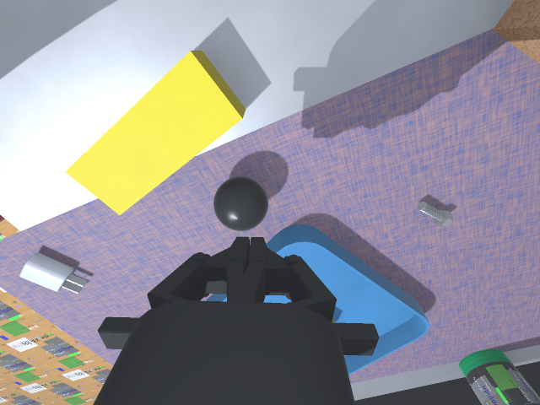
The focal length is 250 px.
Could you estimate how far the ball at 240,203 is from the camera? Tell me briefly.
16.5 centimetres.
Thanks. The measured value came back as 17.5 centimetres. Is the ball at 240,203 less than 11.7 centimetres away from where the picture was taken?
No.
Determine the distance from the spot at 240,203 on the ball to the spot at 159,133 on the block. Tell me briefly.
6.8 centimetres
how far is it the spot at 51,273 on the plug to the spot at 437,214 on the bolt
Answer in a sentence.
I get 35.8 centimetres.
